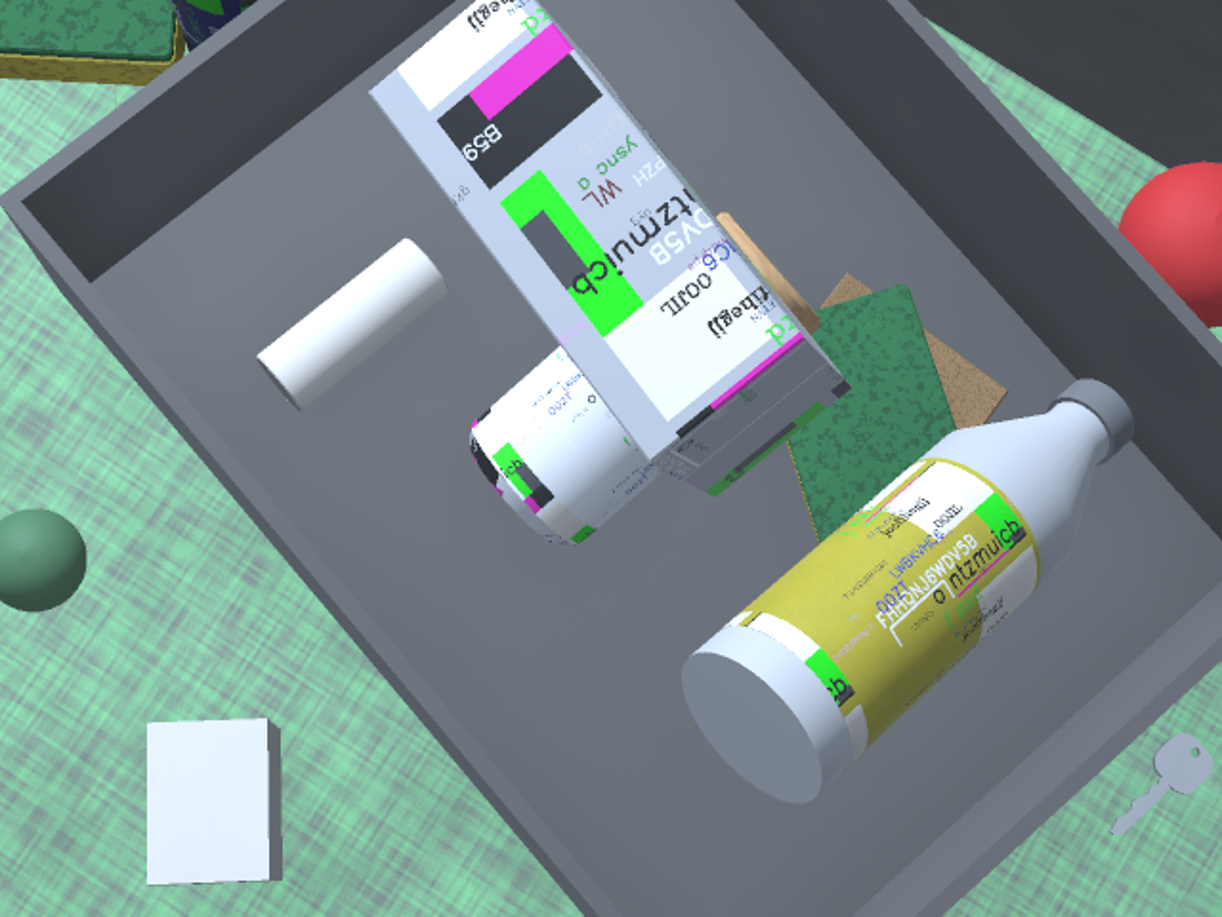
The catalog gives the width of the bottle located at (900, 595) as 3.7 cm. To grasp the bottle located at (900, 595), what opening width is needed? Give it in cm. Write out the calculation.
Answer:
True size = 3.7 cm (your figure)
Answer: 3.7 cm
